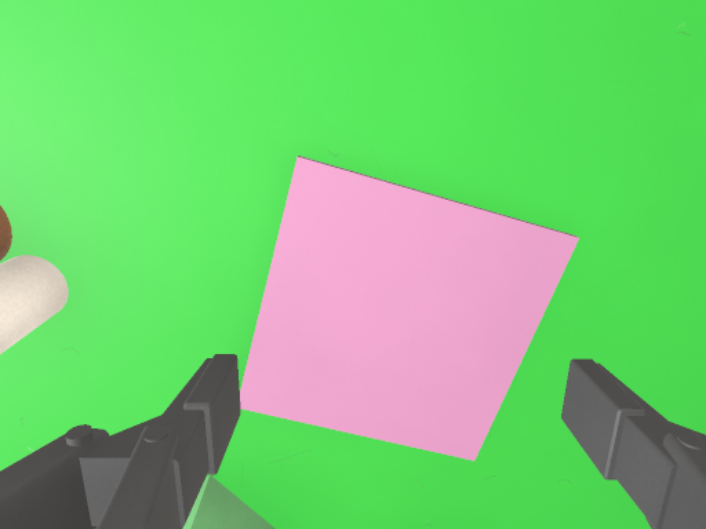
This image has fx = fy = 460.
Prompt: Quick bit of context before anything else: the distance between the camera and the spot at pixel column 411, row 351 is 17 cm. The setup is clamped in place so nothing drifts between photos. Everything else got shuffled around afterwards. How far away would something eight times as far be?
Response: 136 cm

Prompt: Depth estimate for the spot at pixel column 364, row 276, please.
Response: 16 cm

